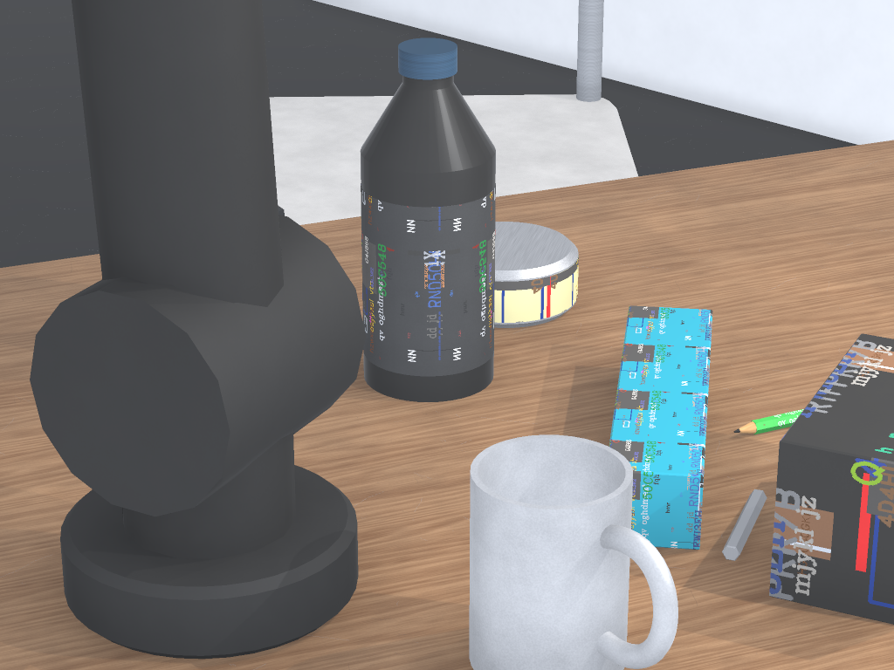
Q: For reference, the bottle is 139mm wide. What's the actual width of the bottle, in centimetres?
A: 13.9
